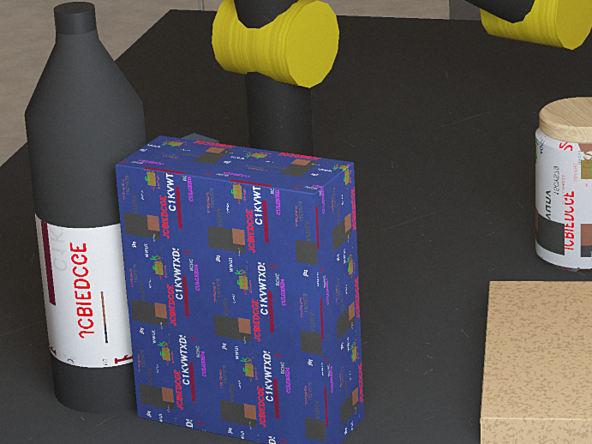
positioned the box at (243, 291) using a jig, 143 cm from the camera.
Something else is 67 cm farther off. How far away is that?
210 cm
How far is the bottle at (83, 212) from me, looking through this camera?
approx. 146 cm
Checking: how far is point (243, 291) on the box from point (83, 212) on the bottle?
approx. 14 cm
